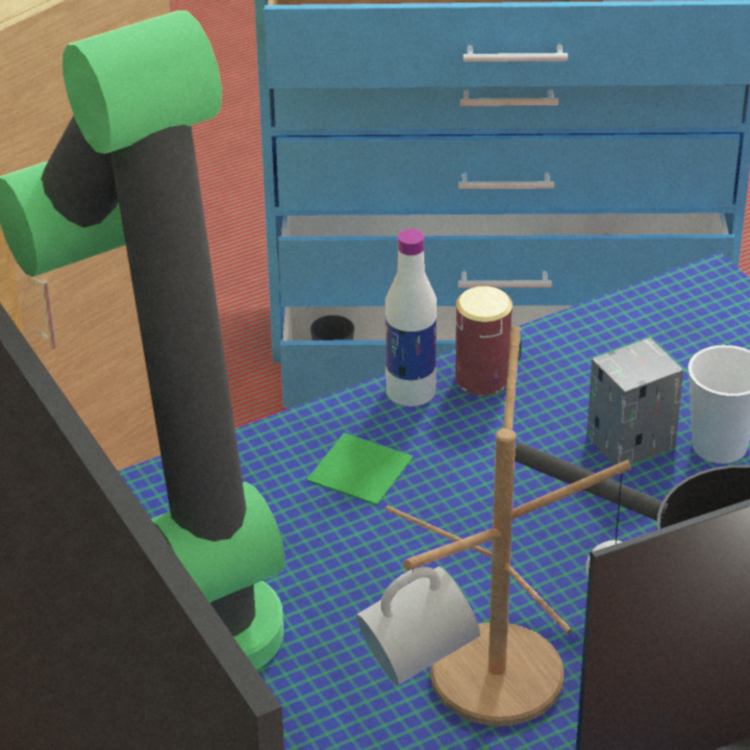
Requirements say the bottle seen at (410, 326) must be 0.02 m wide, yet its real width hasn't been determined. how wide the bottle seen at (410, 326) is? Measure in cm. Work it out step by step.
Depth ≈ 257.7 cm
Edge pixels: (385, 317), (435, 317)
Size in the image = 435 − 385 = 50 px
Focal length ≈ 2190 px
Actual size = depth × size in the image / focal length = 257.7 × 50 / 2190 = 5.9 cm
